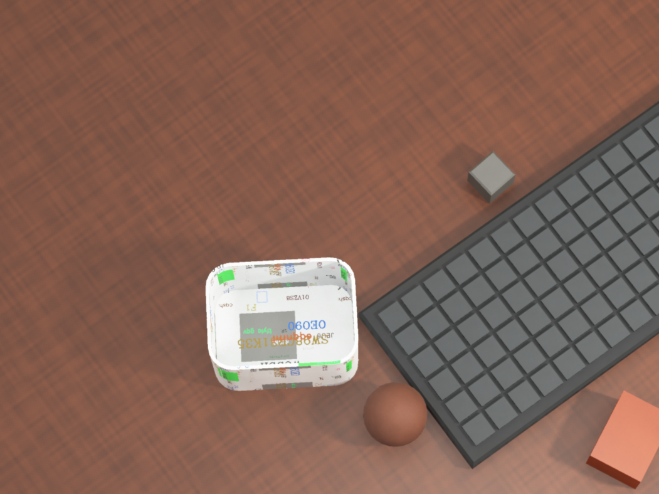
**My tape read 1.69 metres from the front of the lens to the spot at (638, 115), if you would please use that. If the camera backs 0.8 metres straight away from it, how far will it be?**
2.49 metres

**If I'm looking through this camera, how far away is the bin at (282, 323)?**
1.66 metres

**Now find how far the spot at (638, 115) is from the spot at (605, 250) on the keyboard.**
0.11 metres

